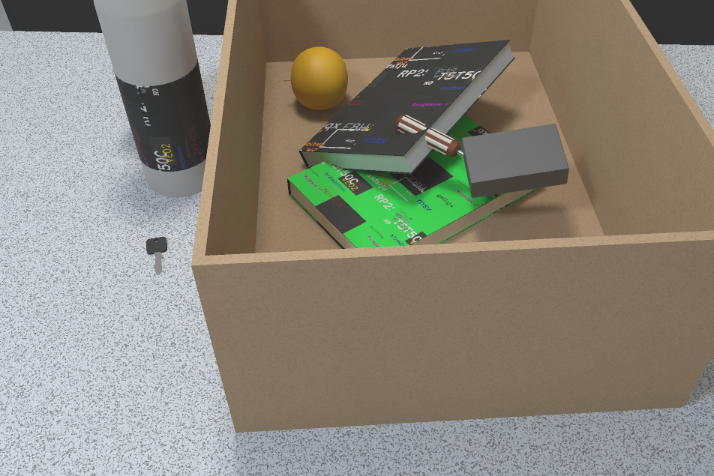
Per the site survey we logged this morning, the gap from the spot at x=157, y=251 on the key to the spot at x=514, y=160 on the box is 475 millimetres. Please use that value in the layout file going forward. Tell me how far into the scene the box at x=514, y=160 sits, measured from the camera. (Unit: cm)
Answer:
89.6
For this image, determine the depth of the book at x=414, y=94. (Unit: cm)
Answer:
104.7
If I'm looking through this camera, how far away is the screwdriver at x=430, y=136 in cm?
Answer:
94.6
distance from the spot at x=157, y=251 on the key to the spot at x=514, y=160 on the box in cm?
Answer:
47.5
